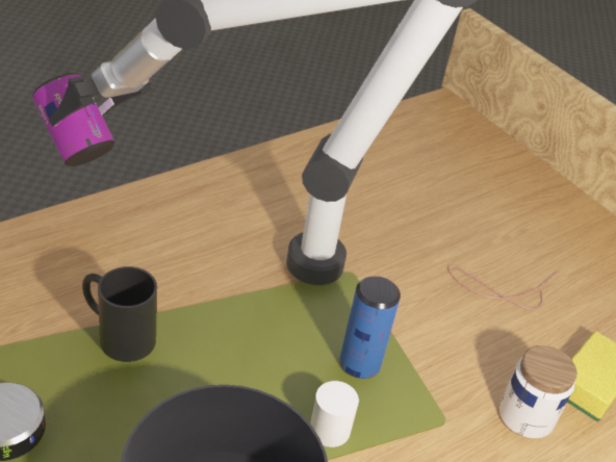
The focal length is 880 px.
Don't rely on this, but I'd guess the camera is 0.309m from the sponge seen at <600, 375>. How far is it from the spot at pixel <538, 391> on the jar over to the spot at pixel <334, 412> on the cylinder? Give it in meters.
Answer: They're about 0.237m apart.
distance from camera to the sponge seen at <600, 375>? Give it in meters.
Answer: Around 1.098m.
